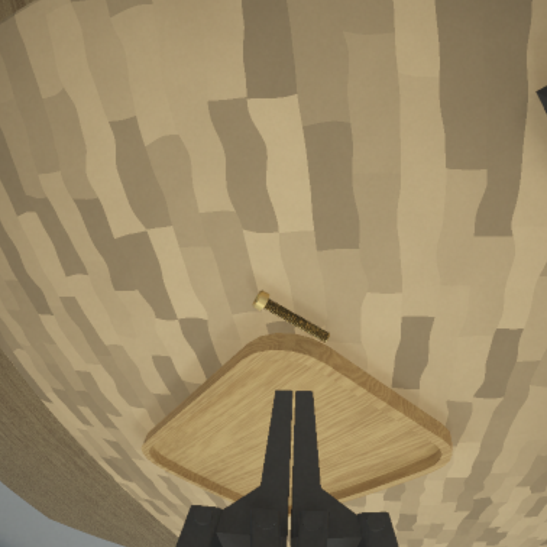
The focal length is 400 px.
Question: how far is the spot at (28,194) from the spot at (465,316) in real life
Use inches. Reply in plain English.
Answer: Approximately 9.3 inches.

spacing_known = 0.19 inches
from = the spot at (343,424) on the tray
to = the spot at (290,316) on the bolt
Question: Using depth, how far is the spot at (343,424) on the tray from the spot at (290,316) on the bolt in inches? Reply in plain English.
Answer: Roughly 4 inches. The 0.19 inches figure must have the wrong number or unit.

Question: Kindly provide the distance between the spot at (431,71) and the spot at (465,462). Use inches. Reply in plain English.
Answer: Approximately 10.5 inches.

